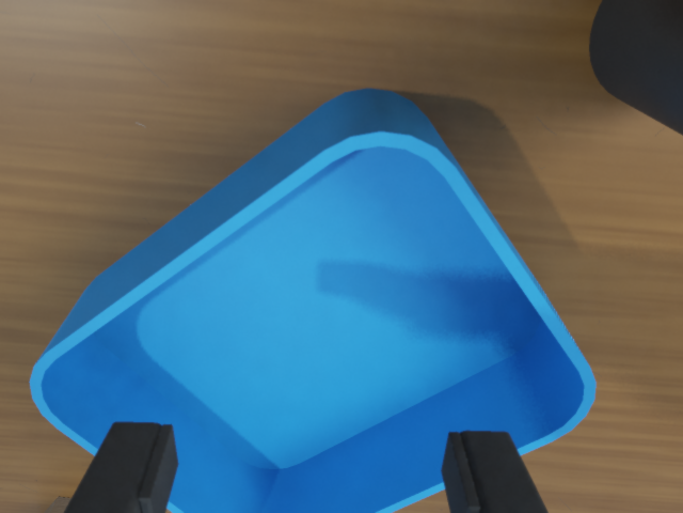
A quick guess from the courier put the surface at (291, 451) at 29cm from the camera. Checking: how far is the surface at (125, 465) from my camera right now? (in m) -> 0.094 meters
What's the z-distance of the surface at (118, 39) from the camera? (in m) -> 0.14 meters
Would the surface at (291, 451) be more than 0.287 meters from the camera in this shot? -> no
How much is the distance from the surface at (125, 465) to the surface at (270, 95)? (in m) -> 0.098 meters
